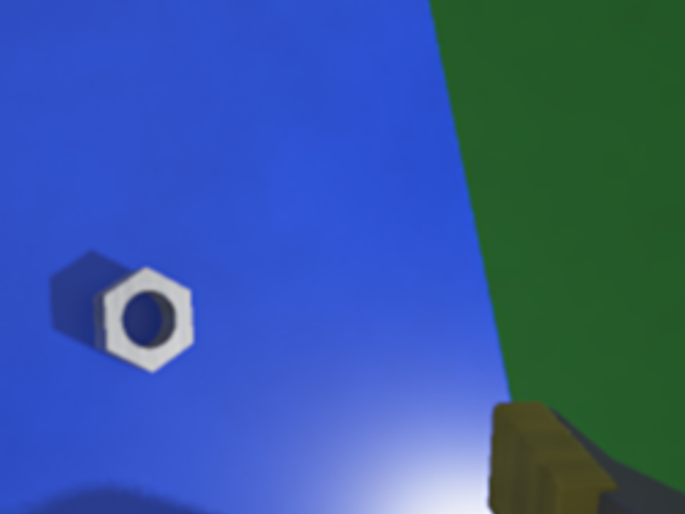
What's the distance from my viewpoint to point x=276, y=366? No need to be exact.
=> 31 cm
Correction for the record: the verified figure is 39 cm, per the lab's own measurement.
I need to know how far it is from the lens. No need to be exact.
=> 39 cm
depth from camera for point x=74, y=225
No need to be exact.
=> 35 cm
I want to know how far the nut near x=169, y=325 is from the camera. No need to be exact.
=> 36 cm
